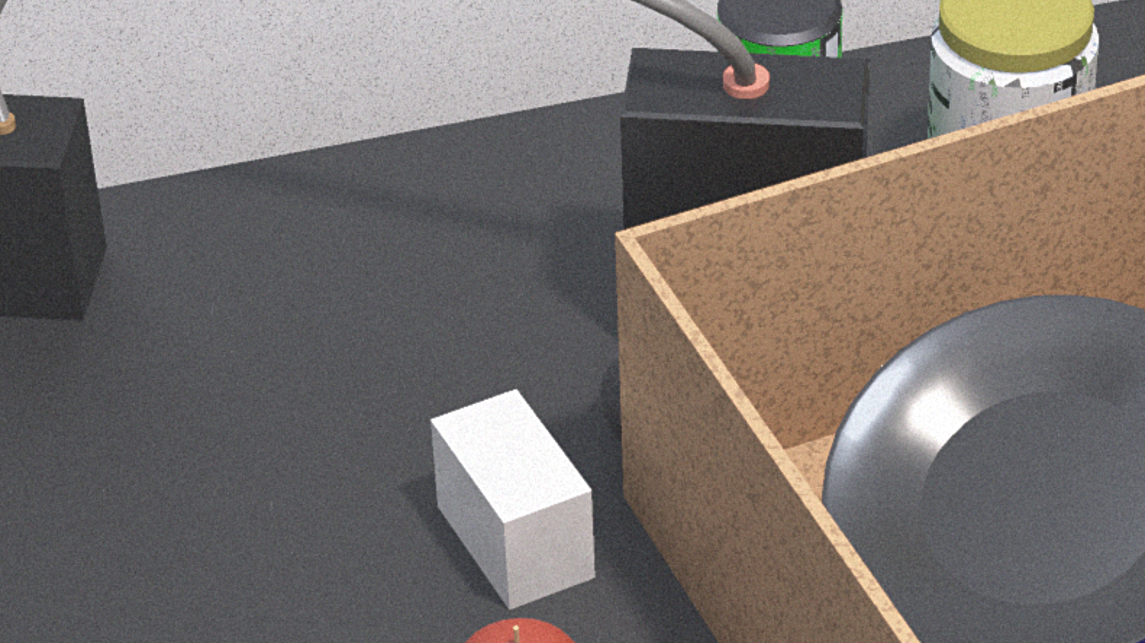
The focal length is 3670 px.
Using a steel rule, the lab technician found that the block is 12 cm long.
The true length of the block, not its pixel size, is 12 cm.
